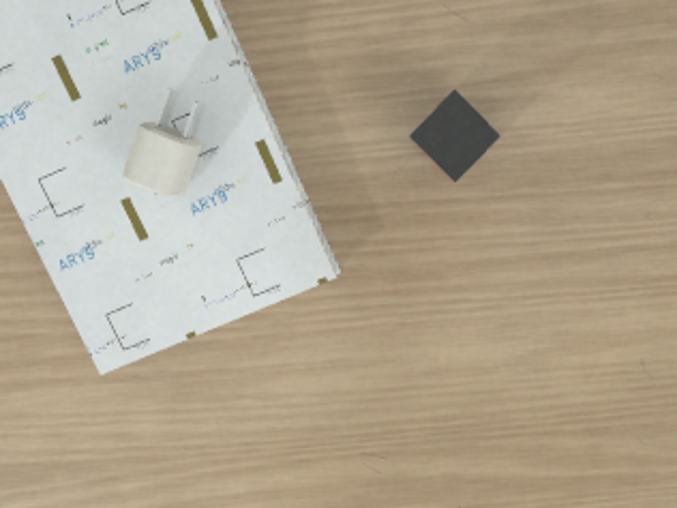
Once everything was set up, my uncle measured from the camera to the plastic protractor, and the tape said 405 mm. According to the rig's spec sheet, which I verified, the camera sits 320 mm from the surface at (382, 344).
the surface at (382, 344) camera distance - 320 mm.
